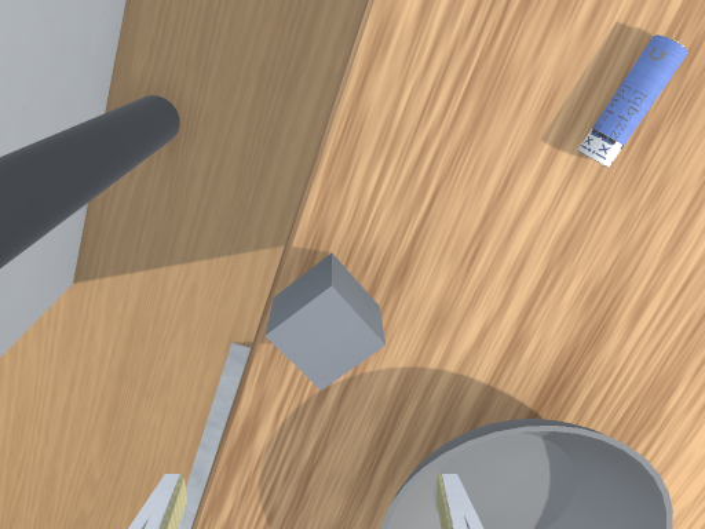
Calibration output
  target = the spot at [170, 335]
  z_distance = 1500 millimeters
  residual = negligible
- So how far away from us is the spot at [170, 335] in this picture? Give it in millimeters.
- 1500 mm
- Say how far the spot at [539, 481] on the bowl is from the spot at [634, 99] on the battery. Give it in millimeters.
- 234 mm
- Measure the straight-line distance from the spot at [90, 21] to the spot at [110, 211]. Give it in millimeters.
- 457 mm
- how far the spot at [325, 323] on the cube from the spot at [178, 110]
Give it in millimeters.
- 1133 mm
